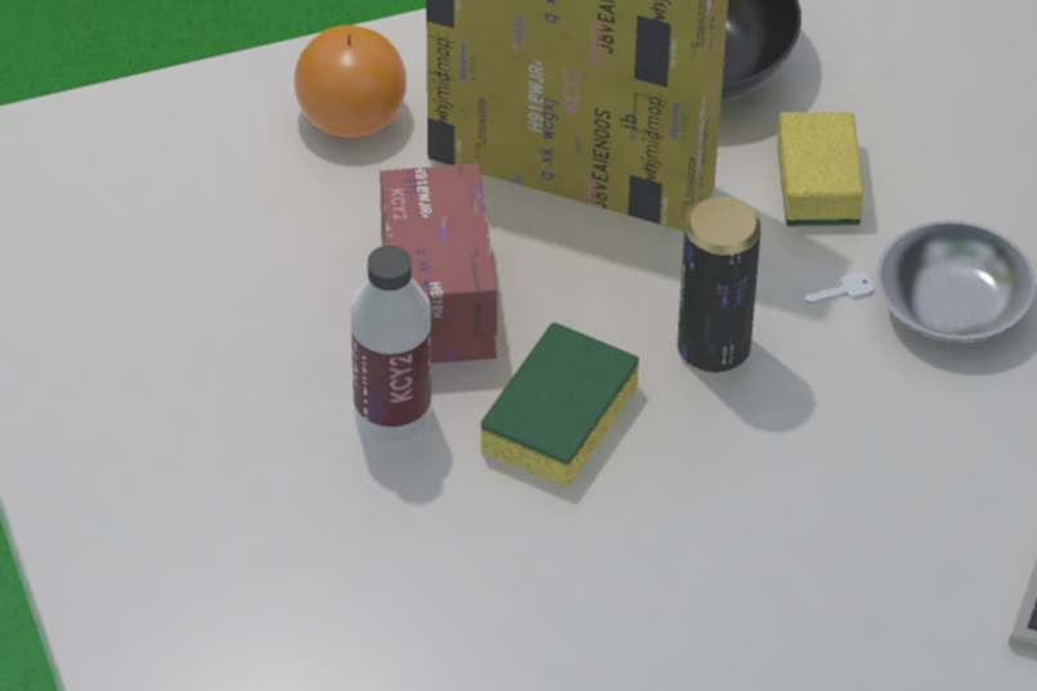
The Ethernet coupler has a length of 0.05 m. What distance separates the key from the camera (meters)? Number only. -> 2.88
